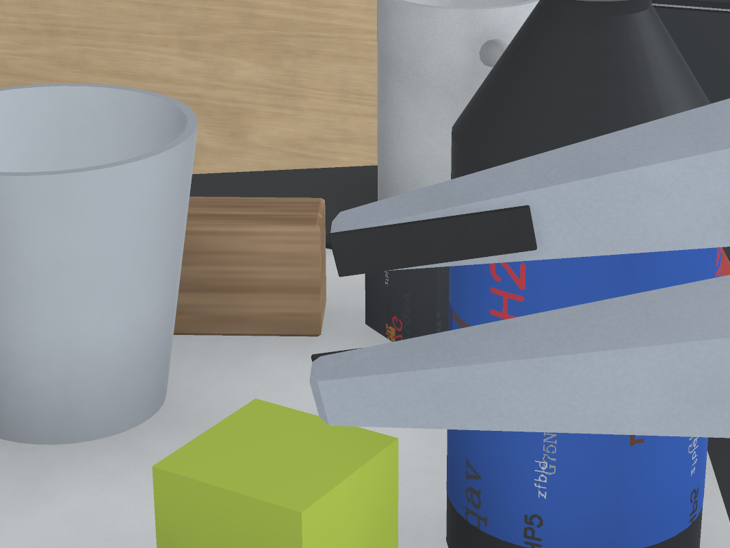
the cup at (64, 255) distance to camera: 49.8 cm
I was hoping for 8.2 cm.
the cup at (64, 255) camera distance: 49.8 cm
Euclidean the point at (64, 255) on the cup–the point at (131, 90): 7.9 cm
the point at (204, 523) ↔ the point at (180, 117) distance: 15.6 cm
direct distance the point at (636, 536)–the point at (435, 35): 26.9 cm
